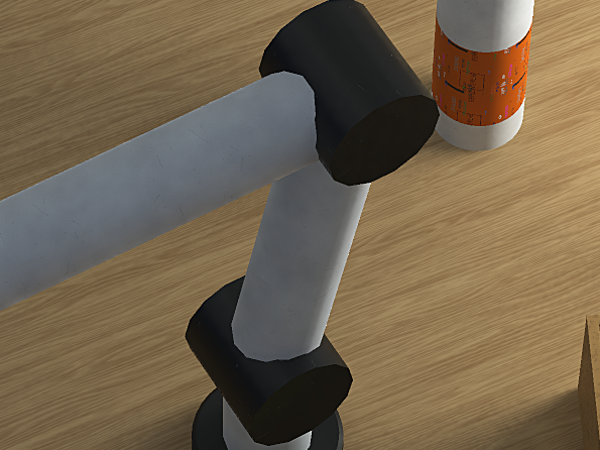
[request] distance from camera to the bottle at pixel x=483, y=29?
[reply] 3.95 metres
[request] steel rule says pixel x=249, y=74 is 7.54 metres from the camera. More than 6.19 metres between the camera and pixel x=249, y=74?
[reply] yes
